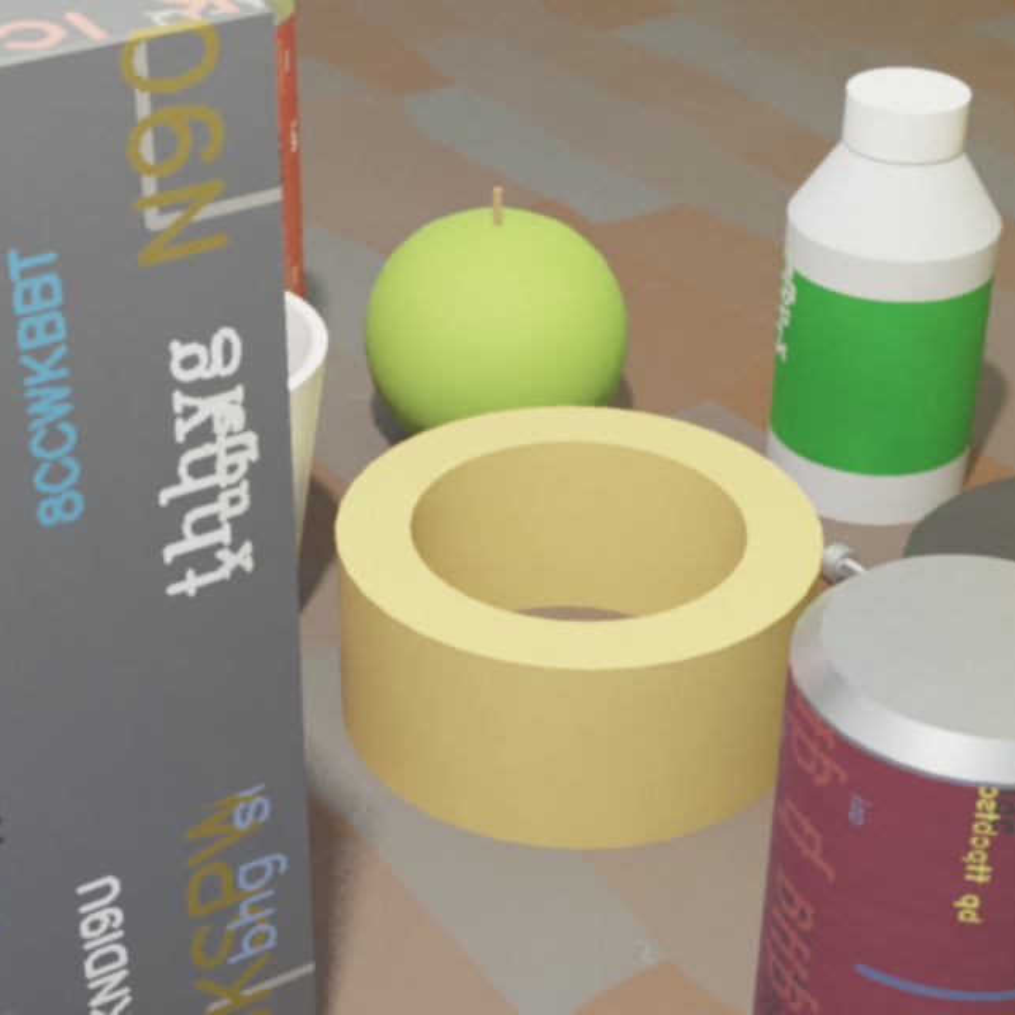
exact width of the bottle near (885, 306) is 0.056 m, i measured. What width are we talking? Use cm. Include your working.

Real size ≈ 5.6 cm (given)
There's nothing to calculate: the width is 5.6 cm.
